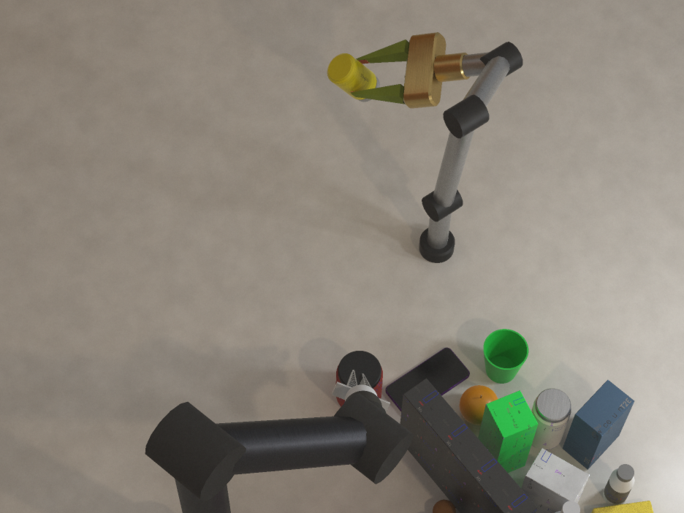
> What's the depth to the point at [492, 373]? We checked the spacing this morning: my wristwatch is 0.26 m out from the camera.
It's about 2.82 m away.
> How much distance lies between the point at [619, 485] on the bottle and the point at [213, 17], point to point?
Close to 1.39 m.
